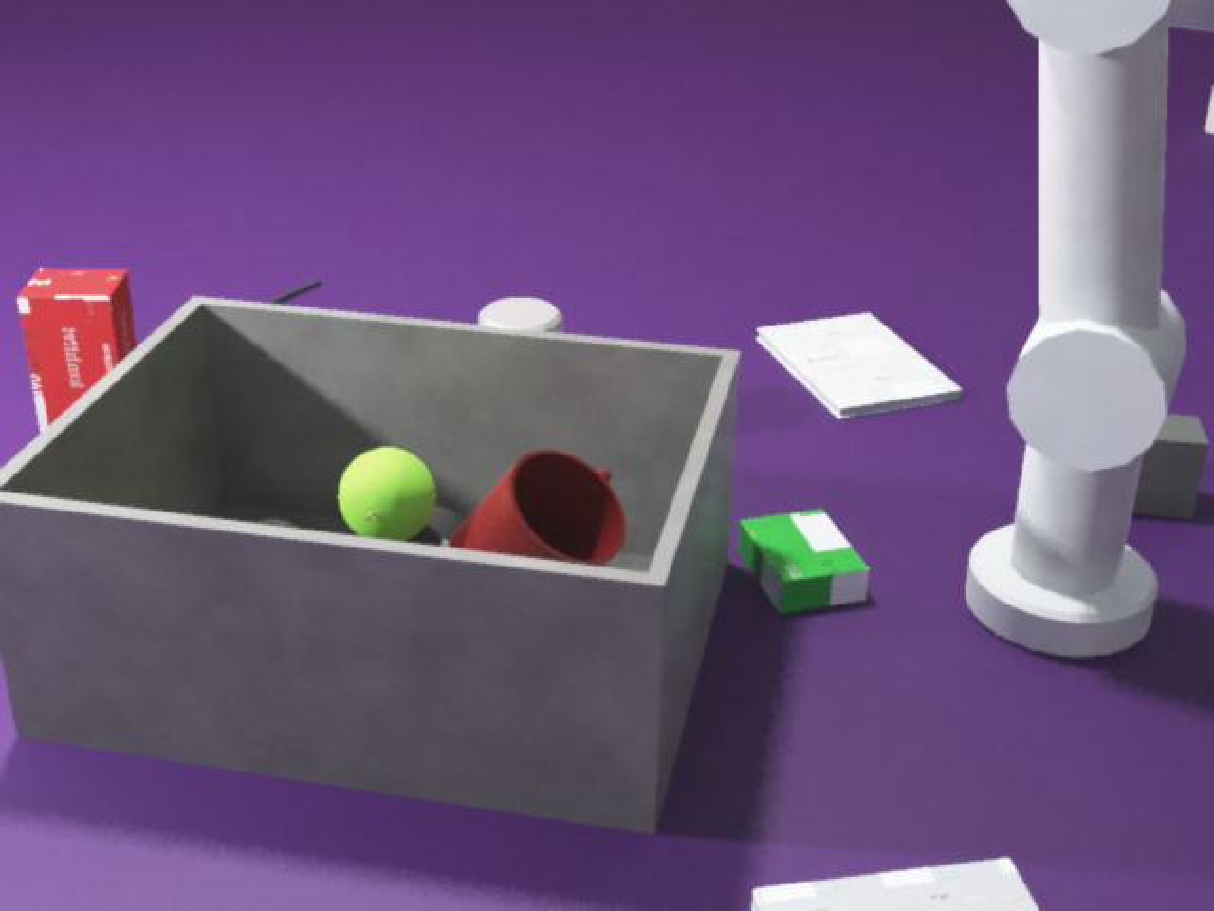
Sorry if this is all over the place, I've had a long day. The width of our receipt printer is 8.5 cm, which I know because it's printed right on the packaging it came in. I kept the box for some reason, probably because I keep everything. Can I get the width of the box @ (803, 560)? 7.4 cm
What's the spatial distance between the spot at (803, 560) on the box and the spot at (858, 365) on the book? 37 cm
